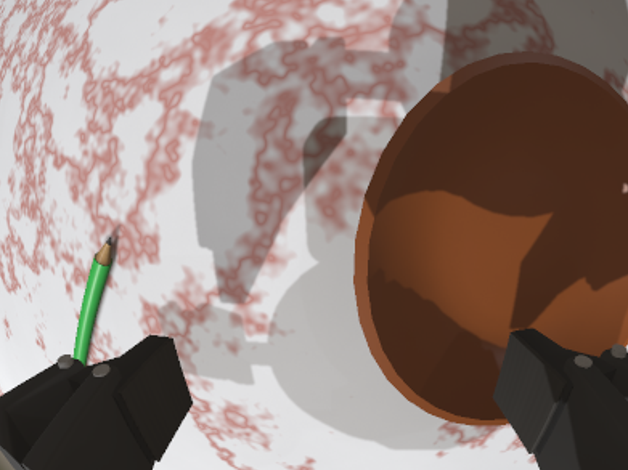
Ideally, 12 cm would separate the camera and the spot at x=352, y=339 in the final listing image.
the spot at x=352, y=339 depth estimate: 9 cm
